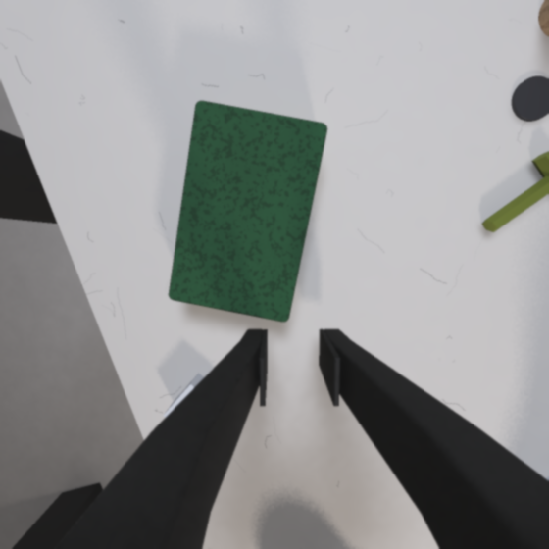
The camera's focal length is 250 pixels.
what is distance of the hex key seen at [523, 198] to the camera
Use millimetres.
About 137 mm.
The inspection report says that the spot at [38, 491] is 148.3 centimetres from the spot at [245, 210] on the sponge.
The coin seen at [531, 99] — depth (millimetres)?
About 127 mm.
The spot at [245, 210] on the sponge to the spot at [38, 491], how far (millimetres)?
1483 mm.
